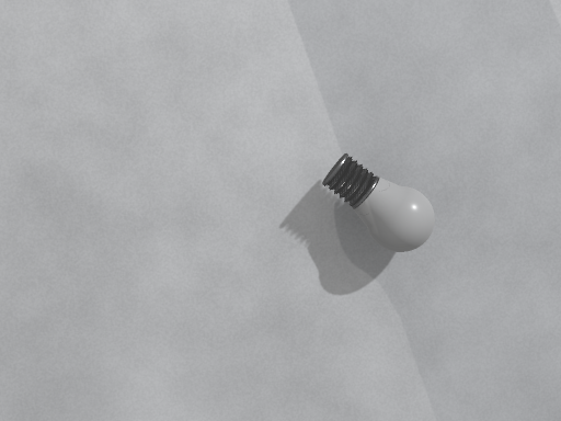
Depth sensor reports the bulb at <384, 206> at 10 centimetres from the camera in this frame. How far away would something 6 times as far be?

60 centimetres

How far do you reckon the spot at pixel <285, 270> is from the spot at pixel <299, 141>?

3.6 centimetres

